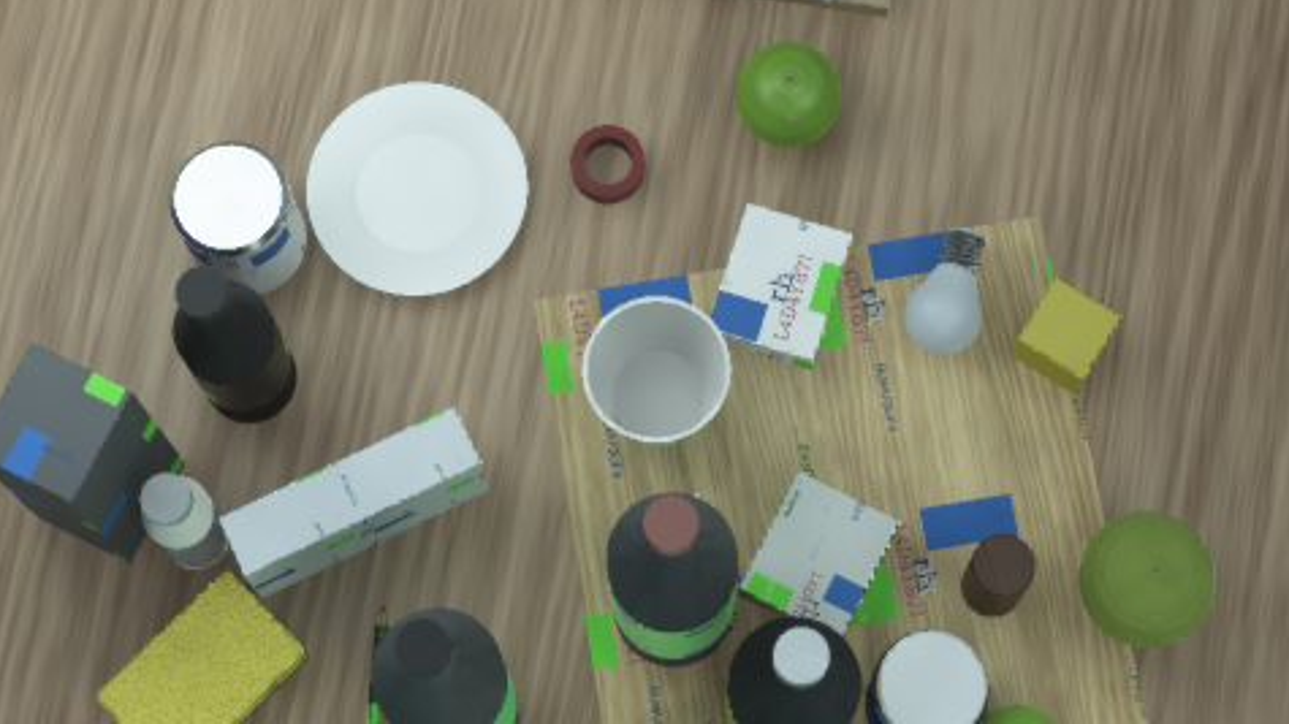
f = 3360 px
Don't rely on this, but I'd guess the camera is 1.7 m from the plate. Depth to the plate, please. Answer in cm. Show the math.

Actual size: about 14.1 cm
Edges: (308, 188), (525, 188)
Apparent size = 525 - 308 = 217 px
Depth = focal length * actual size / apparent size = 3360 * 14.1 / 217 = 218.3 cm
